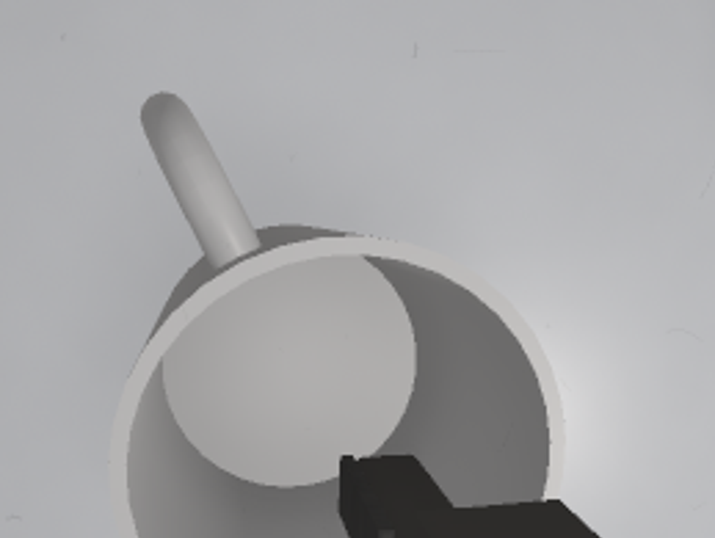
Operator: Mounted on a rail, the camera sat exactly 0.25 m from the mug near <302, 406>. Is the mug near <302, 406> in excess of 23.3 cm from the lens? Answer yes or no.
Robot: yes
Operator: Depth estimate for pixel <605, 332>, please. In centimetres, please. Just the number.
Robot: 27.2
